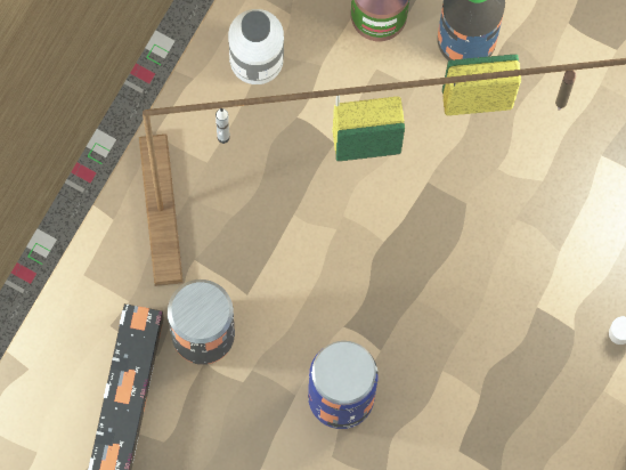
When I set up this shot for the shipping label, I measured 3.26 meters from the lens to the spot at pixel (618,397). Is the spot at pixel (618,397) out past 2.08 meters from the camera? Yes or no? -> yes
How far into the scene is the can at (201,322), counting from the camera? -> The camera sees the can at (201,322) at a depth of 3.15 meters.
